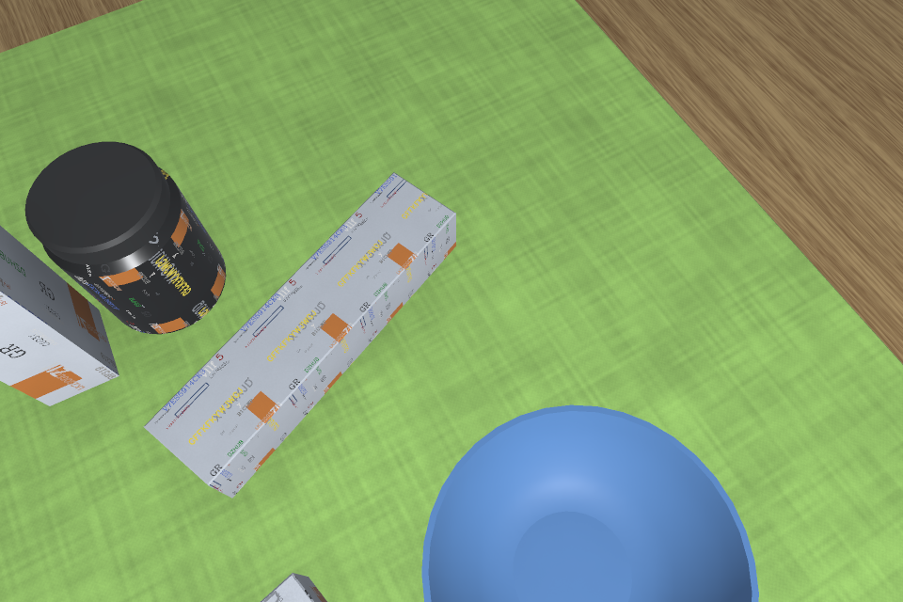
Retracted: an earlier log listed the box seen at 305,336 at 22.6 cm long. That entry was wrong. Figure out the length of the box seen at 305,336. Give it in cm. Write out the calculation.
Depth ≈ 36.1 cm
Endpoints: (185, 465), (429, 195)
Span in the image = √((429 - 185)² + (465 - 195)²) = 364 px
Focal length ≈ 670 px
Actual span = depth × span in the image / focal length = 36.1 × 364 / 670 = 19.6 cm
